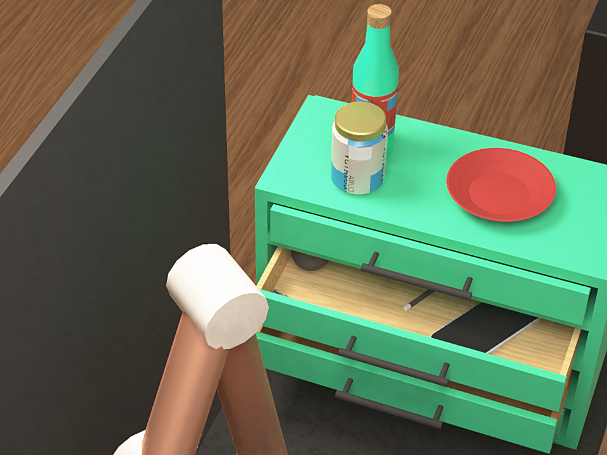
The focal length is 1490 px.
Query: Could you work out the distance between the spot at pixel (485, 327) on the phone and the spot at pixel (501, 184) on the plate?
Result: 0.2 m
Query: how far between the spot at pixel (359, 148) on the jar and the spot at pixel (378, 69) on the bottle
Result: 0.11 m
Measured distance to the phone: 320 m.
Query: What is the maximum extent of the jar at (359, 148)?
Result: 0.12 m
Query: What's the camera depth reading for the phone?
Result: Roughly 2.02 m. The 320 m figure must have the wrong number or unit.
